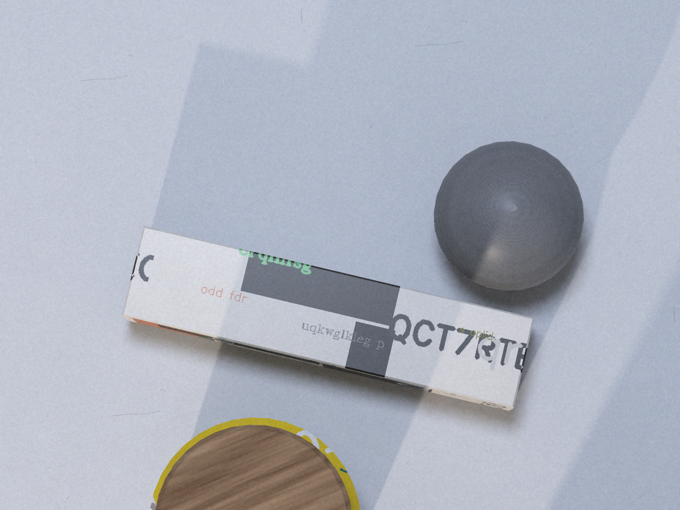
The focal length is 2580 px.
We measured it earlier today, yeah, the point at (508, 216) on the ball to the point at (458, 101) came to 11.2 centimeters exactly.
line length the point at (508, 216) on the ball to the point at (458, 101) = 11.2 centimeters
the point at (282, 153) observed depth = 144.9 centimeters
